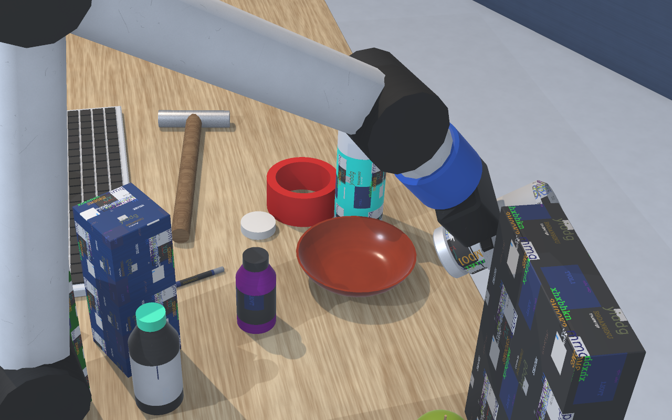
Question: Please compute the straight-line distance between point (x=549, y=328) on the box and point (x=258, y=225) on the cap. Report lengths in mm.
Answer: 578

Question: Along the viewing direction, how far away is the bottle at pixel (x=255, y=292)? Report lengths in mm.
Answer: 1079

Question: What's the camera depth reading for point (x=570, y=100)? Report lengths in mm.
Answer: 3050

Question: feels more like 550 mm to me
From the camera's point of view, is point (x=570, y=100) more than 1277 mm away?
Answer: yep

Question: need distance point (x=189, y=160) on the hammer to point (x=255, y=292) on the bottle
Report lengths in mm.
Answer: 350

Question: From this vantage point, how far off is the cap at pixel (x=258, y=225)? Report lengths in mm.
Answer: 1266

